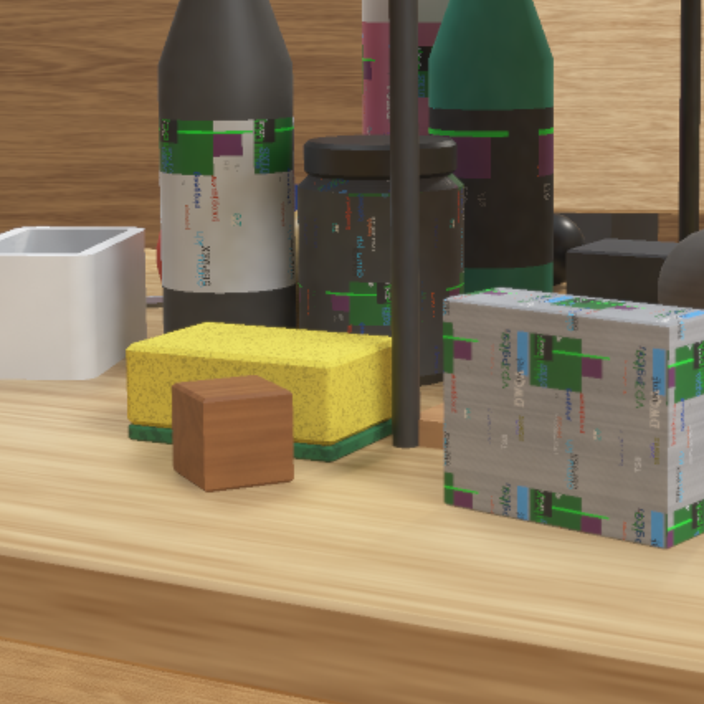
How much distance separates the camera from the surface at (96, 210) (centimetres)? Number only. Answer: 365.3
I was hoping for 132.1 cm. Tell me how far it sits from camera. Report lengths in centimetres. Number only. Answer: 365.3
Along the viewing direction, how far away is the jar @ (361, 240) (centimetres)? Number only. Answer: 79.8
